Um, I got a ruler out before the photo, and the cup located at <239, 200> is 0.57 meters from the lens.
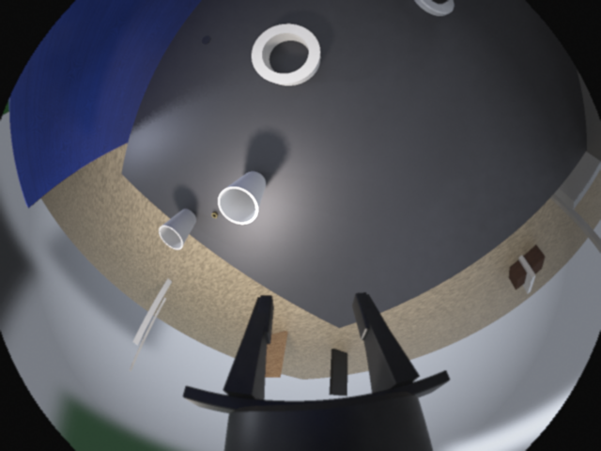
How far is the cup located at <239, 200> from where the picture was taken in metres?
0.57 meters

